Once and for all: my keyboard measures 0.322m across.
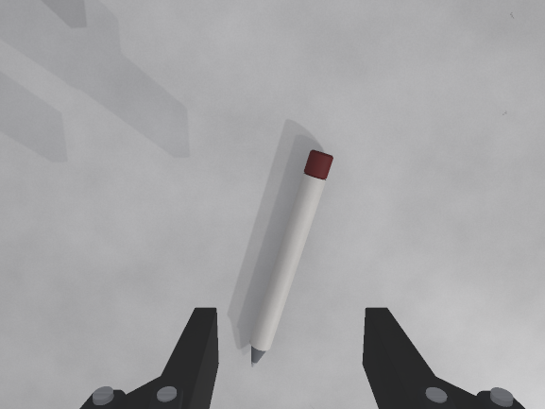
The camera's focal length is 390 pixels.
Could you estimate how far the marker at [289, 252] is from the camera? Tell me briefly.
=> Estimated at 0.214m.
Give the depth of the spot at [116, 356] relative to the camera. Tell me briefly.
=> About 0.238m from the camera.
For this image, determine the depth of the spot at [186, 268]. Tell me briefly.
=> Estimated at 0.227m.
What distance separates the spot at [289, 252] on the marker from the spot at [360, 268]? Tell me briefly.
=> Around 0.048m.
